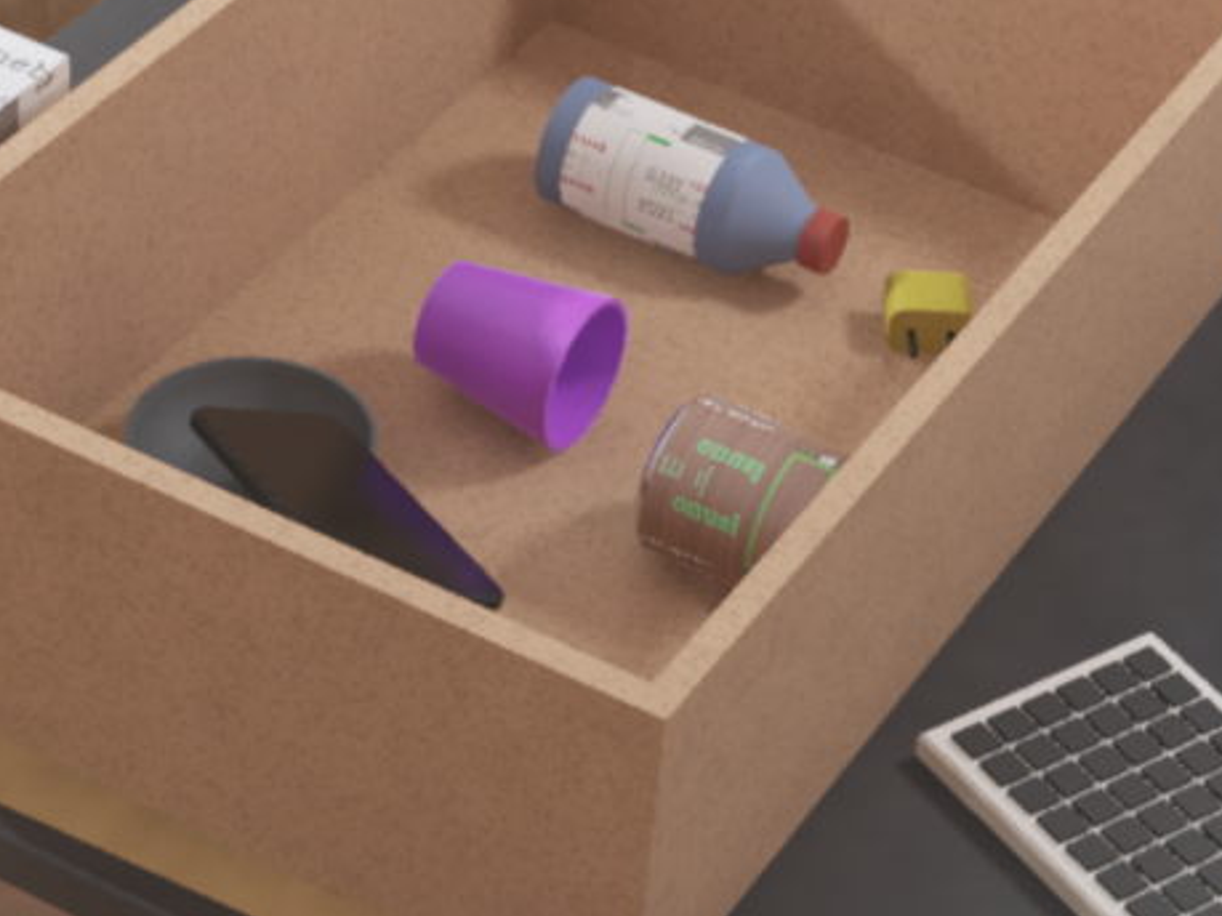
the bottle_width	0.2ft
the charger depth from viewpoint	6.1ft
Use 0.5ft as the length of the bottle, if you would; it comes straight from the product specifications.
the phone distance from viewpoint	5.3ft
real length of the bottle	0.5ft
